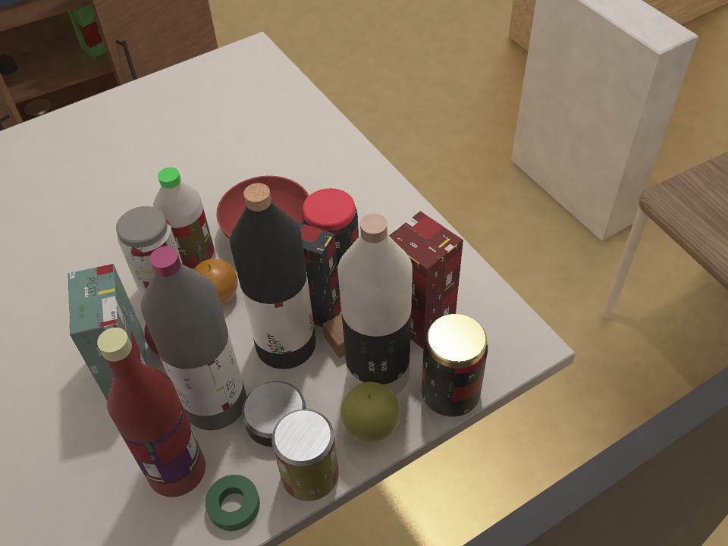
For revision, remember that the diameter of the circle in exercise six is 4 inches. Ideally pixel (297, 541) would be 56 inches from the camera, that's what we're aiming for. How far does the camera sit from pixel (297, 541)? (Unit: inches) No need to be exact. About 71 inches.
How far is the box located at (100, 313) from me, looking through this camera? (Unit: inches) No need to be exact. The box located at (100, 313) sits about 39 inches away.
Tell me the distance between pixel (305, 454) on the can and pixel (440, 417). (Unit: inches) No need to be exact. roughly 9 inches
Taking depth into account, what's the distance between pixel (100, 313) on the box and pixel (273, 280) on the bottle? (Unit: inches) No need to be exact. 9 inches or so.
